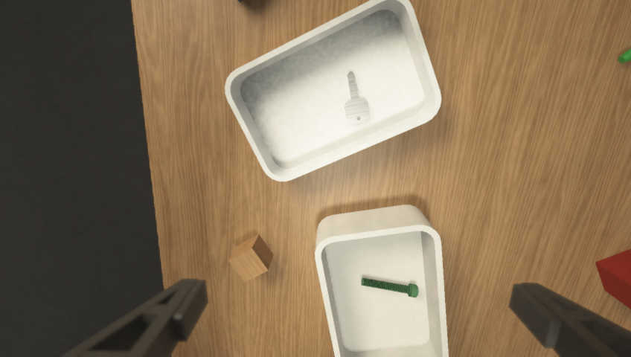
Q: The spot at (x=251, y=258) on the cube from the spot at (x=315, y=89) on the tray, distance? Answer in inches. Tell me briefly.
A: Around 7.8 in, point to point.
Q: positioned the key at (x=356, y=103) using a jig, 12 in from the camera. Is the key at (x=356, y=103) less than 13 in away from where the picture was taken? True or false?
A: True.
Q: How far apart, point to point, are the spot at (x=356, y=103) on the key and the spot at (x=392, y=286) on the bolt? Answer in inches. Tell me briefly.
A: 8.8 in
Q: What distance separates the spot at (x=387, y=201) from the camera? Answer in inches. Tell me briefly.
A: Depth: 13.4 in.
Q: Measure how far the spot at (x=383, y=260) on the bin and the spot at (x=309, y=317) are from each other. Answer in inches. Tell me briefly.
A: 5.1 in
